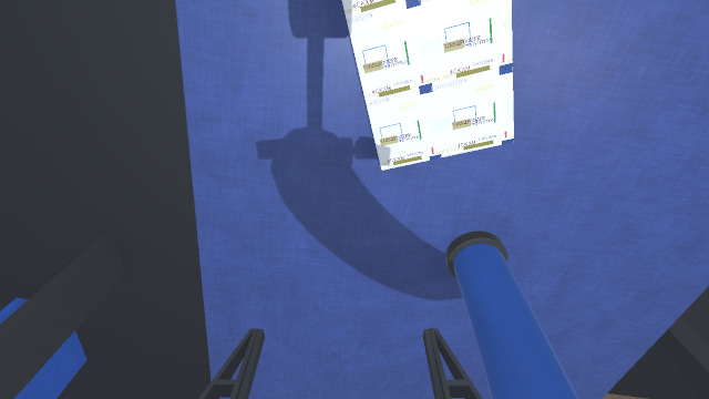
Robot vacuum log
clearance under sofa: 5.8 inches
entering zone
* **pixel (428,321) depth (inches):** 24
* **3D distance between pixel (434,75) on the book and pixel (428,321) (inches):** 17
